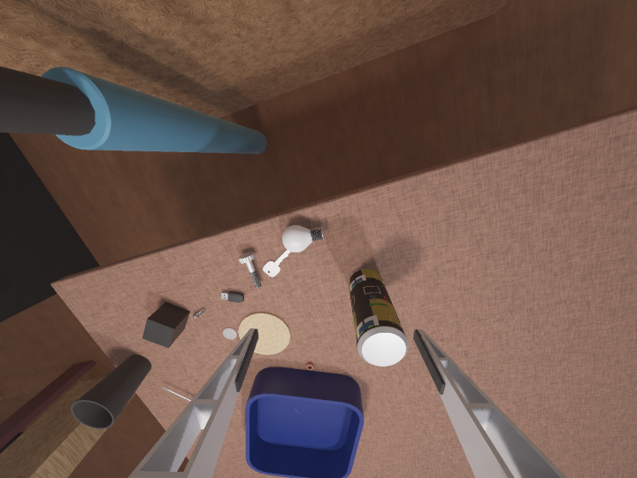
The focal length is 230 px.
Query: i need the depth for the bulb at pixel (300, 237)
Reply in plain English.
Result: Around 12 inches.
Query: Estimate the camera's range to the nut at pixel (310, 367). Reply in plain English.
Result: I'd say 16.7 inches.
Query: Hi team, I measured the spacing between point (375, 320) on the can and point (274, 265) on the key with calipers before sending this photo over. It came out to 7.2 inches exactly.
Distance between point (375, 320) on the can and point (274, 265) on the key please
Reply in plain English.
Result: 7.2 inches
